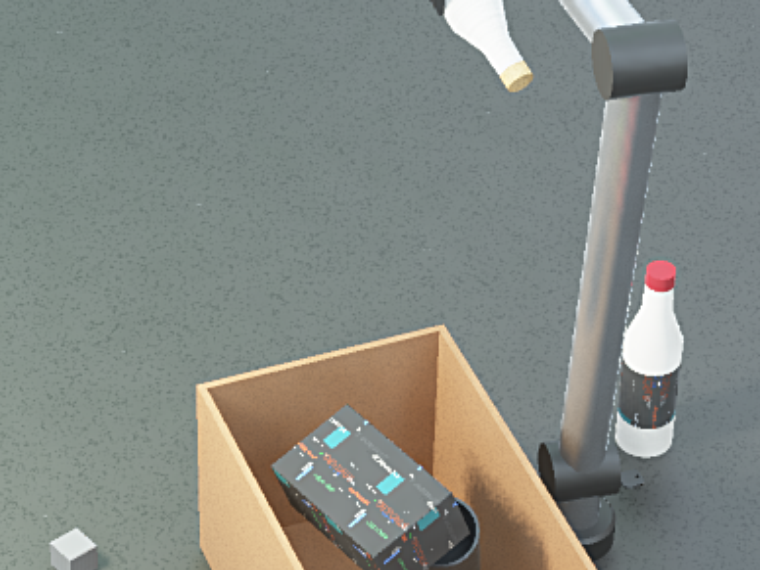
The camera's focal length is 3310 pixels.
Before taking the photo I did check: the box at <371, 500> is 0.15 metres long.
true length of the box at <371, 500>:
0.15 metres.
